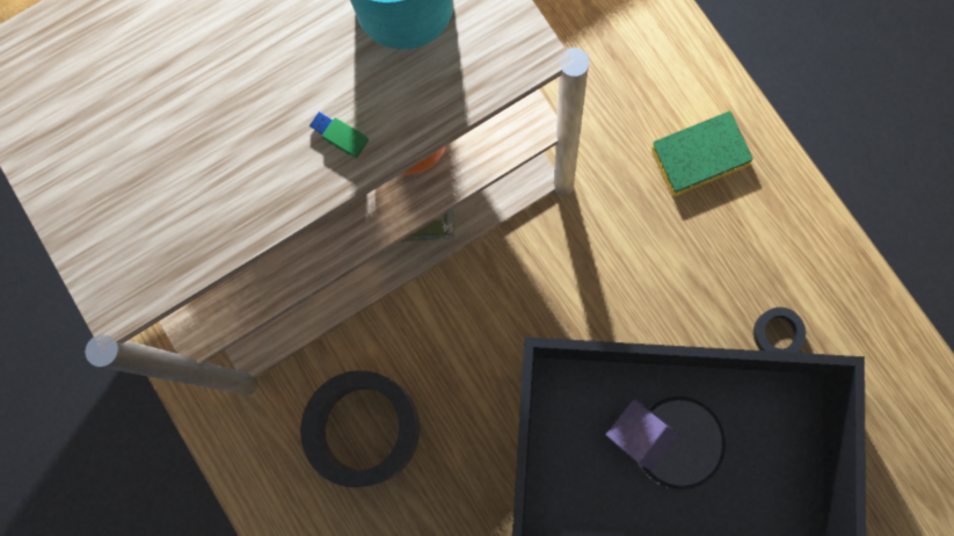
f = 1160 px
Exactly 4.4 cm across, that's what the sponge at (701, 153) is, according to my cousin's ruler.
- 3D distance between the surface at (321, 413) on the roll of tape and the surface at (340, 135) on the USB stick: 30 cm
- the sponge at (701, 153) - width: 4.4 cm
